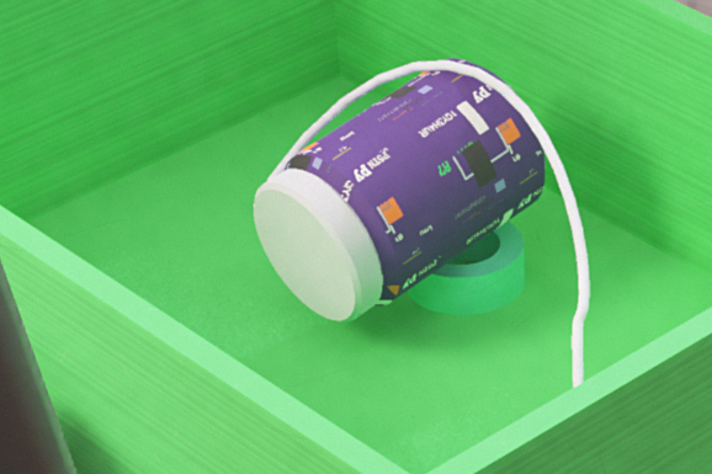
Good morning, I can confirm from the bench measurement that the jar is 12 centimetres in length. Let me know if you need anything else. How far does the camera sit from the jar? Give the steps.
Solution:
Real span = 12.0 cm (from the question)
Edges: (277, 272), (518, 111)
Span in pixels = sqrt((518 - 277)**2 + (272 - 111)**2) = 290 px
Focal length ~ 2690 px
Distance = focal length * real span / span in pixels = 2690 * 12.0 / 290 = 111.3 cm
